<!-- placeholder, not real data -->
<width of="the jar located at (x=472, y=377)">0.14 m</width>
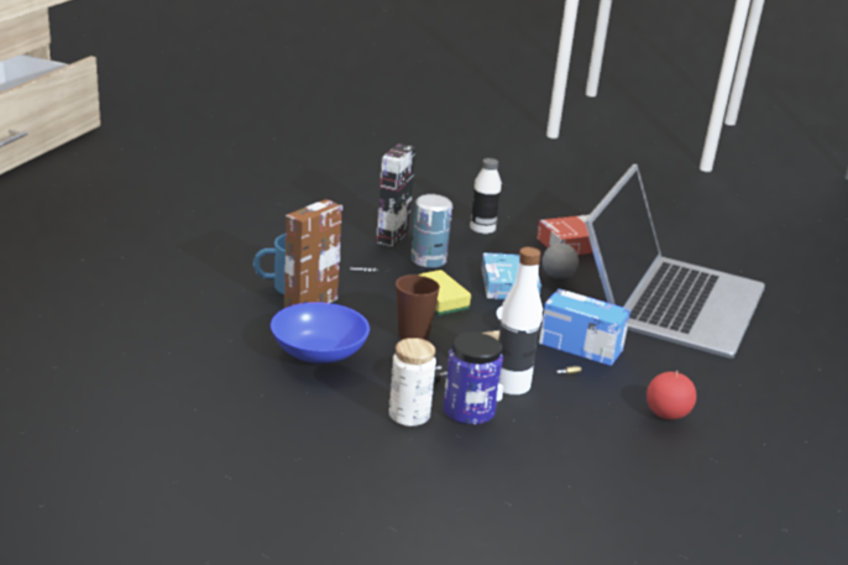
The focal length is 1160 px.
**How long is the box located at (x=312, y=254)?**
0.17 m

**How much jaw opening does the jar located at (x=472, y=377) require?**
0.08 m

